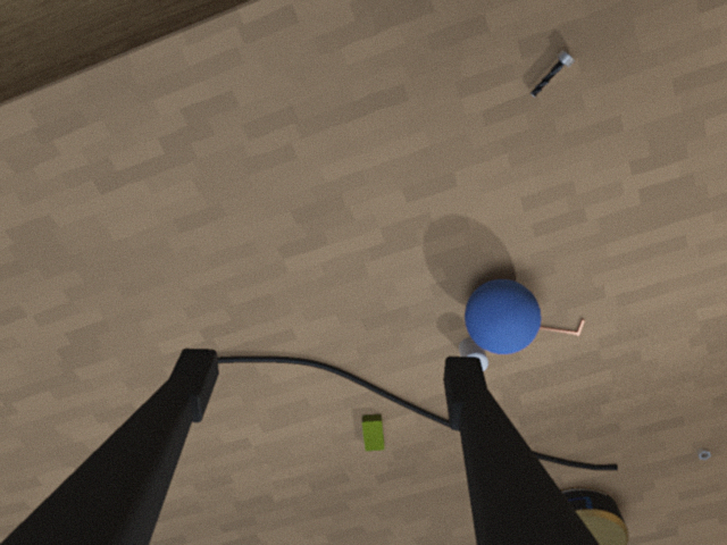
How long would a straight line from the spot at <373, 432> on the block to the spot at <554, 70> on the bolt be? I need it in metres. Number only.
0.33
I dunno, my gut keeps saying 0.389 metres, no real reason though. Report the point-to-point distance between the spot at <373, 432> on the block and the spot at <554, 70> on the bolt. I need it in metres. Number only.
0.33
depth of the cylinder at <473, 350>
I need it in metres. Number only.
0.507
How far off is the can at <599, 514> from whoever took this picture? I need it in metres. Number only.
0.574
